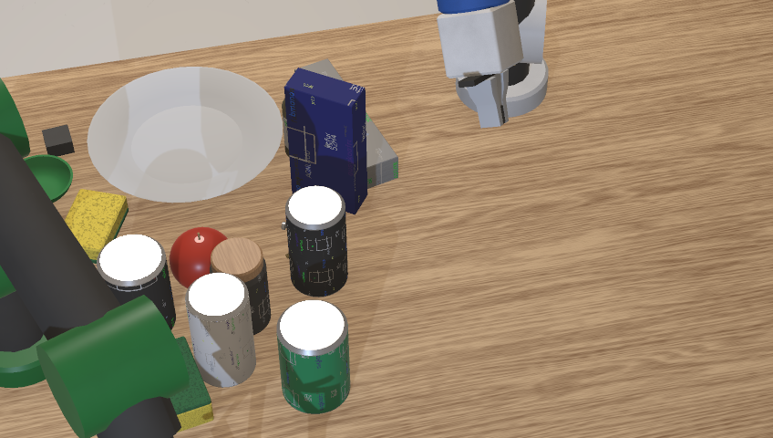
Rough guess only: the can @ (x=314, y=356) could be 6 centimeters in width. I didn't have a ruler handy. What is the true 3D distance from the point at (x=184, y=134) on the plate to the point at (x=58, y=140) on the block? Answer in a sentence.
The segment joining the point at (x=184, y=134) on the plate and the point at (x=58, y=140) on the block has a length of 15 centimeters.
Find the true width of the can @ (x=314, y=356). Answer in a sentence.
The physical width of the can @ (x=314, y=356) comes out to 7 centimeters.
